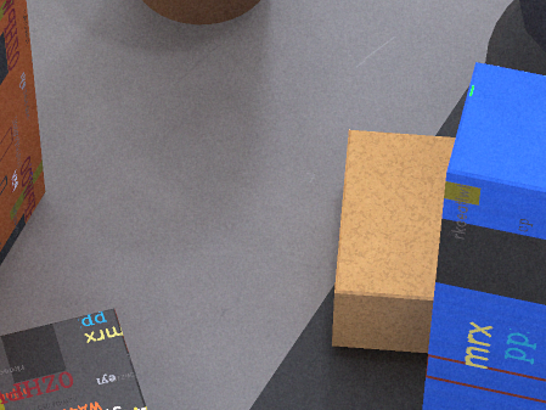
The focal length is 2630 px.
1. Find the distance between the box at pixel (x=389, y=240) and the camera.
approx. 33.9 in
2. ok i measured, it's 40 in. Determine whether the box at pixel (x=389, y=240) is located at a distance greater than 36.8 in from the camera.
yes
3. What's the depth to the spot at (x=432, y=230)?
approx. 40.1 in
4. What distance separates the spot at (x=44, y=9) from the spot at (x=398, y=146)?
approx. 7.3 in
